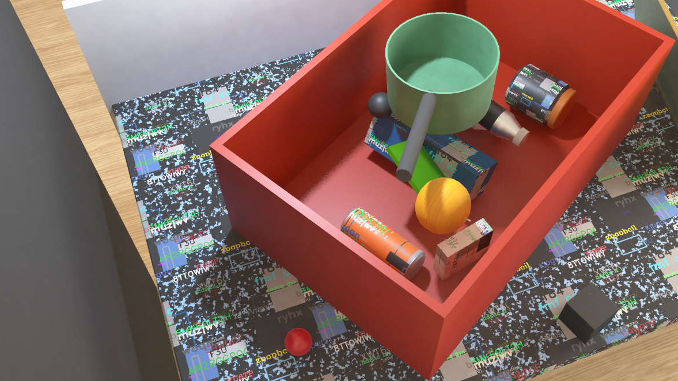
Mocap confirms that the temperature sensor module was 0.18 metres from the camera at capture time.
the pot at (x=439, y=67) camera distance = 1.193 metres
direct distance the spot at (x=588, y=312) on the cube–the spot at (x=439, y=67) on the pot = 0.451 metres
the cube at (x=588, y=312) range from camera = 1.04 metres
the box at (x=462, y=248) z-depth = 1.077 metres
